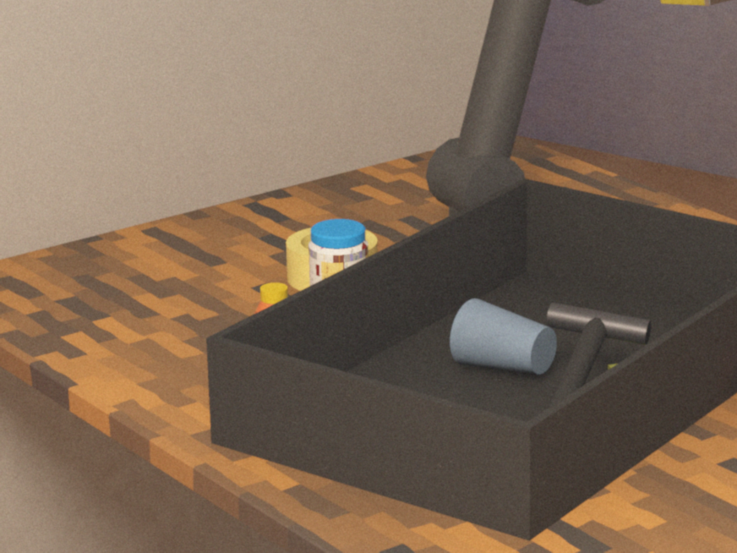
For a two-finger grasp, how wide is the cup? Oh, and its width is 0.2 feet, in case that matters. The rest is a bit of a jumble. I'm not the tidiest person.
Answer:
0.2 feet.
